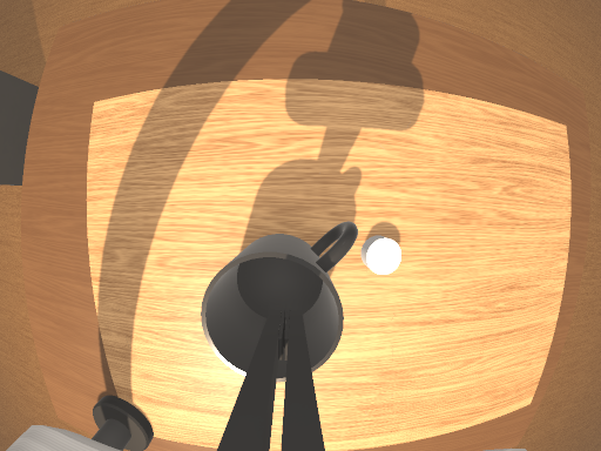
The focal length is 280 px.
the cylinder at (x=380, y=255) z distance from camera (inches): 9.5
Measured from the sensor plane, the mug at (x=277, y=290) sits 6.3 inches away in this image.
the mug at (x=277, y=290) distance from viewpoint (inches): 6.3
